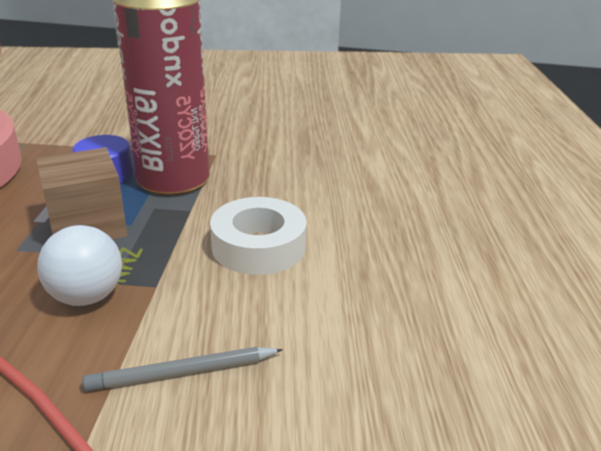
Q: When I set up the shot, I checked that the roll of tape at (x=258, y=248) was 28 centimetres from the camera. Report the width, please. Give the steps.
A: Depth ≈ 28.0 cm (as stated)
Opposite edges: (211, 236), (305, 236)
Size in pixels = 305 − 211 = 94 px
Focal length ≈ 640 px
True size = depth × size in pixels / focal length = 28.0 × 94 / 640 = 4.1 cm
